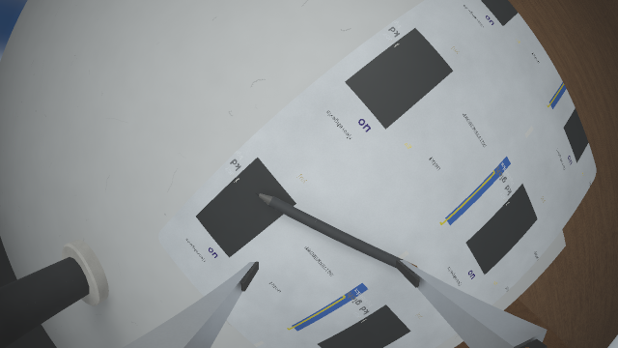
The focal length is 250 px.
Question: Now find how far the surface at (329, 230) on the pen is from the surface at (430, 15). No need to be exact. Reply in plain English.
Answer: ~18 cm

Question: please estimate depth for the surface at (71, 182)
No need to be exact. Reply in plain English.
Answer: About 21 cm.

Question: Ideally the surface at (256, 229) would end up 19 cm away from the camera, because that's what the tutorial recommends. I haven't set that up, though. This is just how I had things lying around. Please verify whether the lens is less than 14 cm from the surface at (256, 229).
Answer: No

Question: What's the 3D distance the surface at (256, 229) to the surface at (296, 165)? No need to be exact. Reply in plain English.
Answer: About 6 cm.

